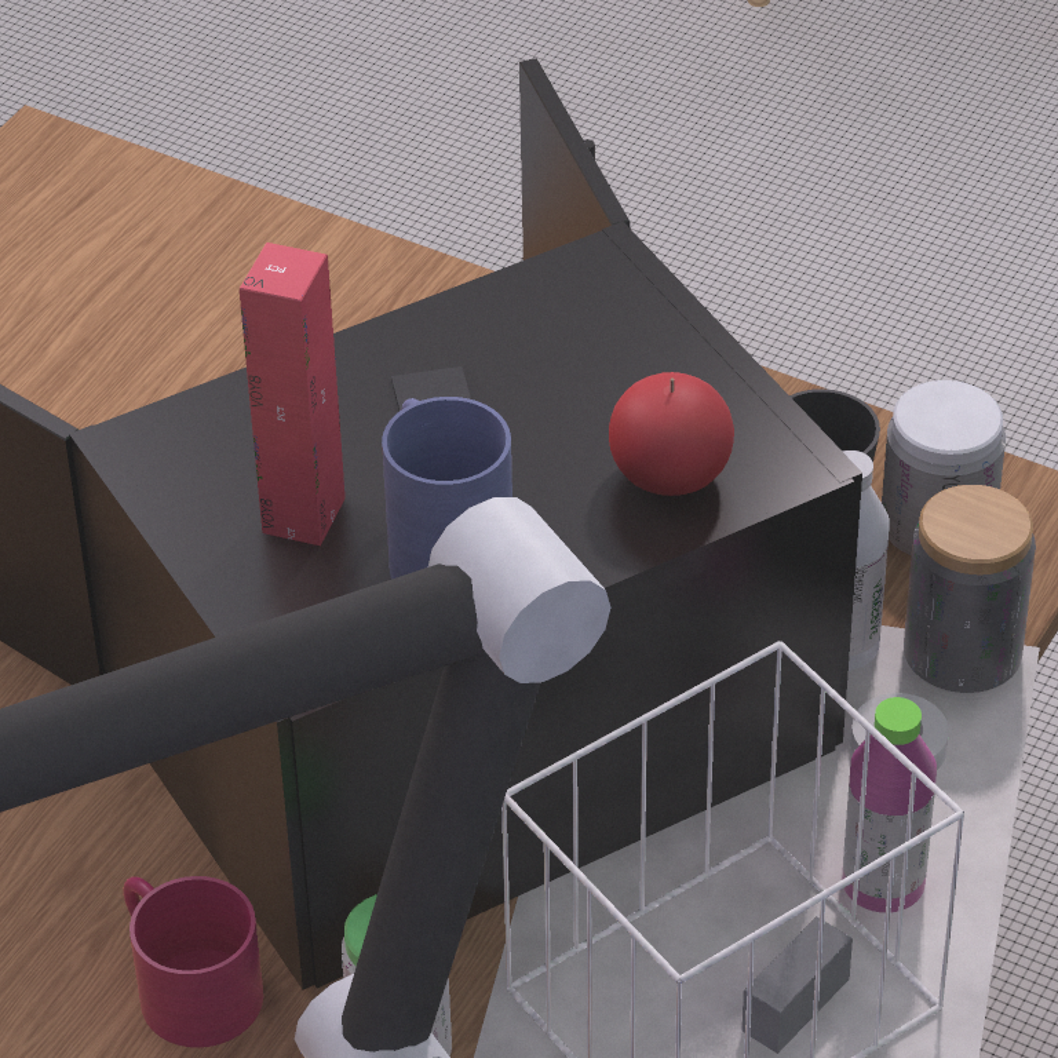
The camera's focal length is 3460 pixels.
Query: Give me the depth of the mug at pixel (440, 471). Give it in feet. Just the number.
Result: 7.2
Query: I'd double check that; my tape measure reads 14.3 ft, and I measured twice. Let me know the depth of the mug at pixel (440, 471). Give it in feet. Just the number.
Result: 14.3
